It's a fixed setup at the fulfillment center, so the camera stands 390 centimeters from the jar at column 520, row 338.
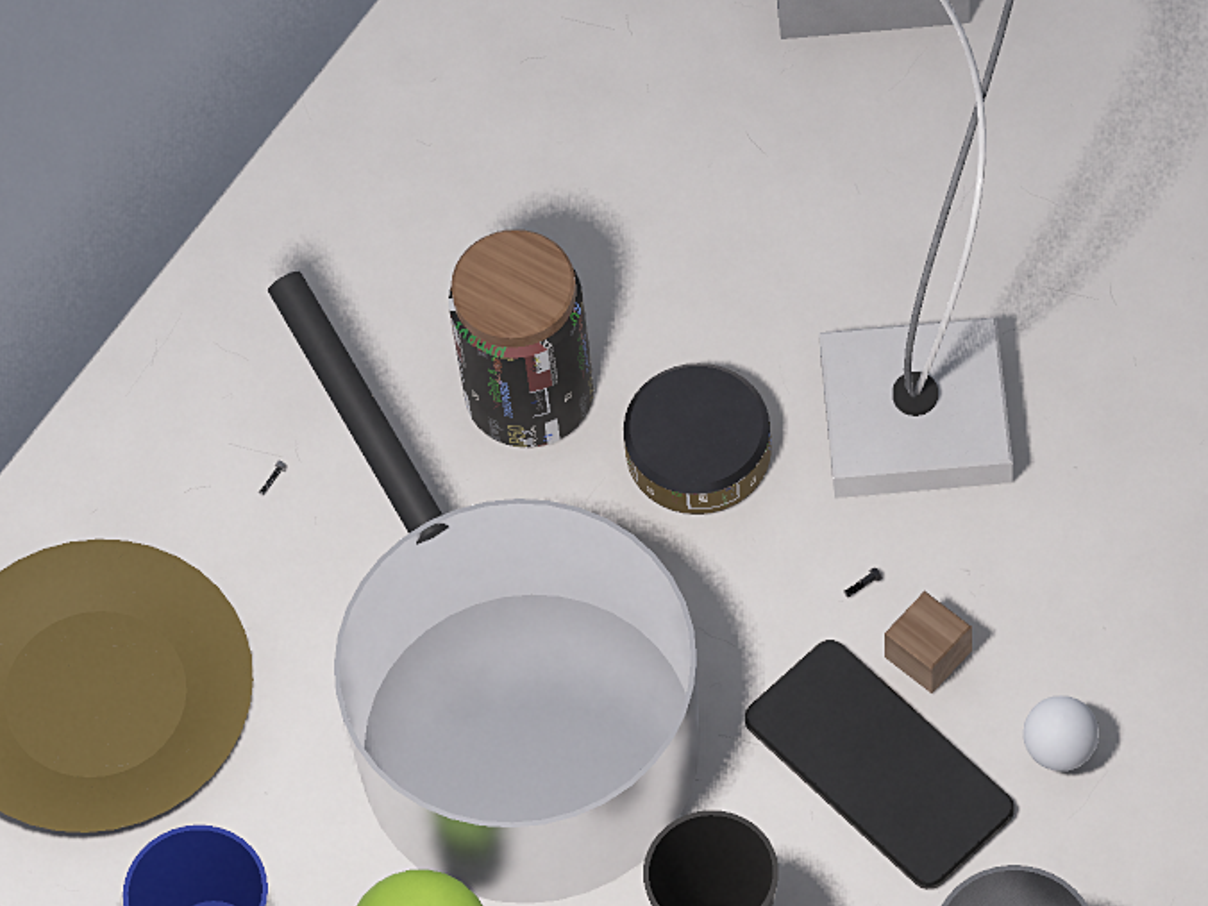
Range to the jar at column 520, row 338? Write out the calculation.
Depth ≈ 390.0 cm (your figure)
No estimate is needed, so the answer is 390.0 cm.
